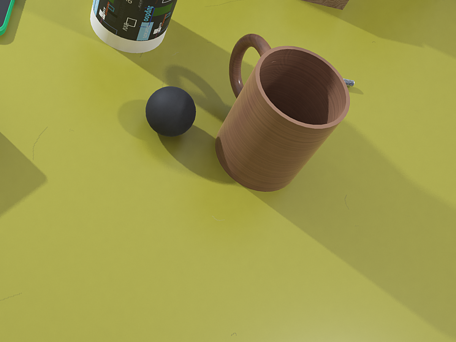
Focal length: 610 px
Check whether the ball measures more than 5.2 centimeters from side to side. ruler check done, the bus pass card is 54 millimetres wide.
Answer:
nope
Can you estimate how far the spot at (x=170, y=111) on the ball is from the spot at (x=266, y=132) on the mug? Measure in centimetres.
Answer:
approx. 7.4 centimeters
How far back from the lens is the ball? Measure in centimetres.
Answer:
approx. 44.8 centimeters
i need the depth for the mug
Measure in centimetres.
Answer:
approx. 42.5 centimeters
